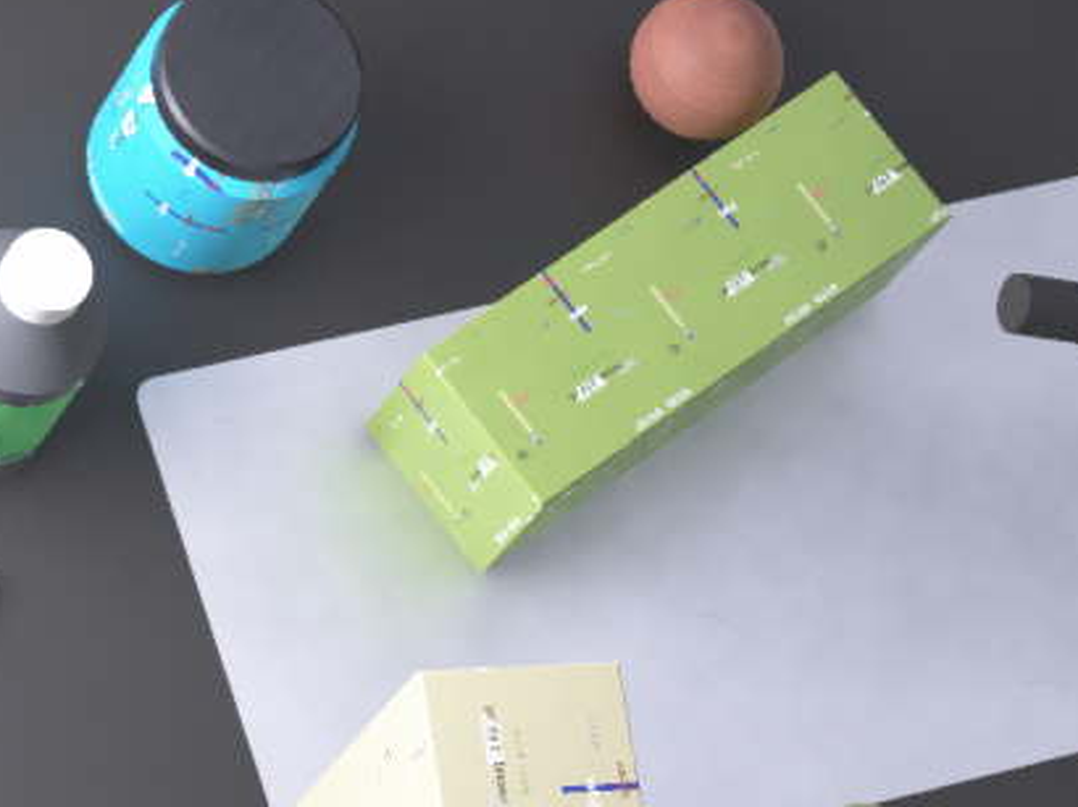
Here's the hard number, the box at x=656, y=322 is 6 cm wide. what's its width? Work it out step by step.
Real span = 6.0 cm, as given
No estimate is needed, so the answer is 6.0 cm.
